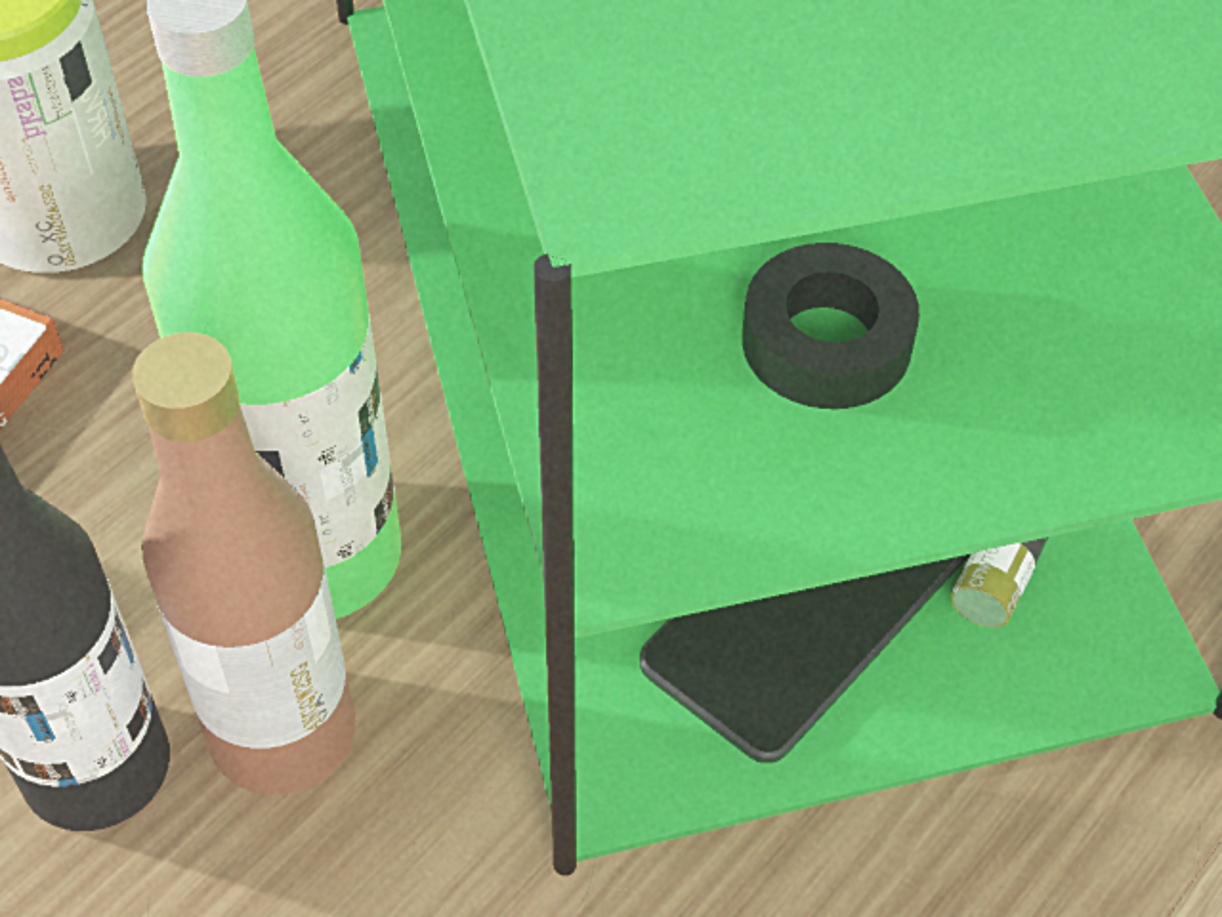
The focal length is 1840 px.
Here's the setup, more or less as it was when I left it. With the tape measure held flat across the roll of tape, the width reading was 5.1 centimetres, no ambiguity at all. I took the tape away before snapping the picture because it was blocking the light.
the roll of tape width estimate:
5.1 centimetres
